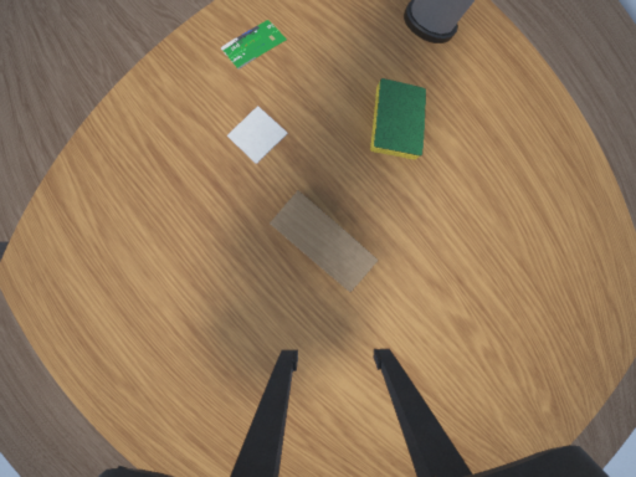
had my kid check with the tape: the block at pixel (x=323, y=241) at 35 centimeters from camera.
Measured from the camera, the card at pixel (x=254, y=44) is 37 centimeters away.
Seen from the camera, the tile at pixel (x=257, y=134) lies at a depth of 37 centimeters.
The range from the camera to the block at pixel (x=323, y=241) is 35 centimeters.
